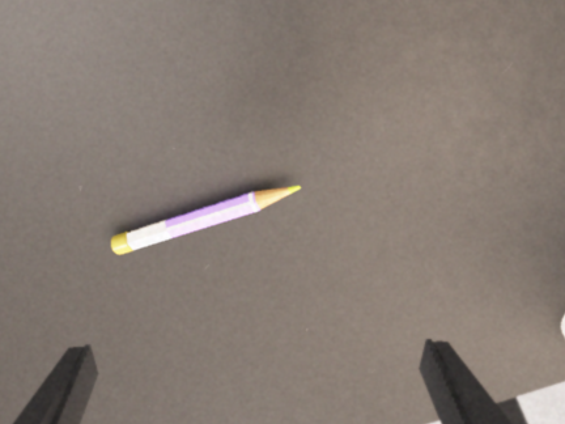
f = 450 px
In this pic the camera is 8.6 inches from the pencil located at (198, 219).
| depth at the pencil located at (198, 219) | 8.6 inches. |
